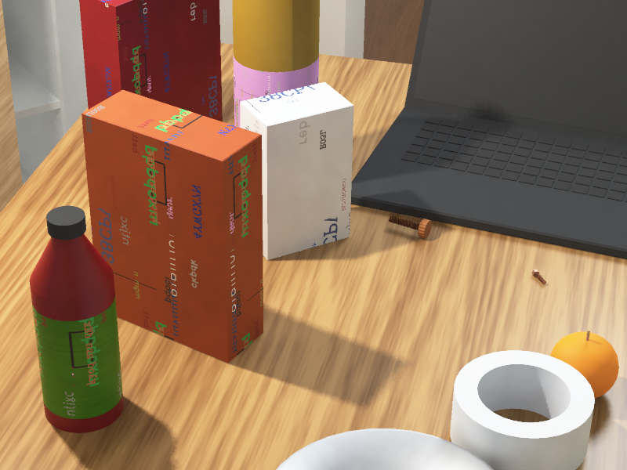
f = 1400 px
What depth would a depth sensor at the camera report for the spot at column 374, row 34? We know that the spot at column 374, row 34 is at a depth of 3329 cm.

That 3329 cm doesn't fit this picture. I'd estimate 3329 mm.

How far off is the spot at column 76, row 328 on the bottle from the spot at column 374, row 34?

2309 mm

